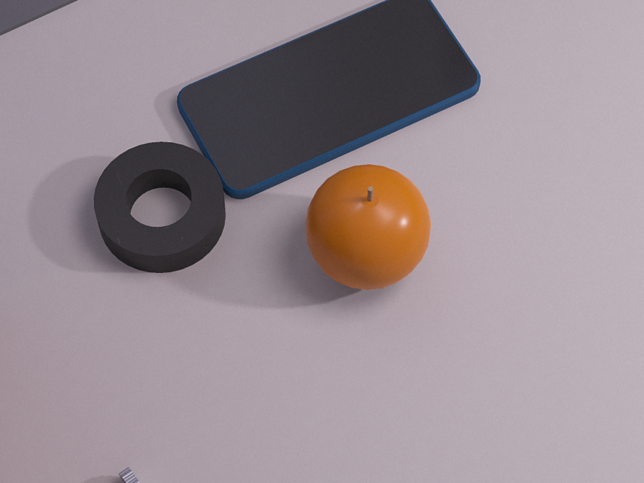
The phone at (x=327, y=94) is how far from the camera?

It's roughly 0.77 m from the lens.

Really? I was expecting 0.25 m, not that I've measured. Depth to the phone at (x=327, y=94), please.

It's roughly 0.77 m from the lens.

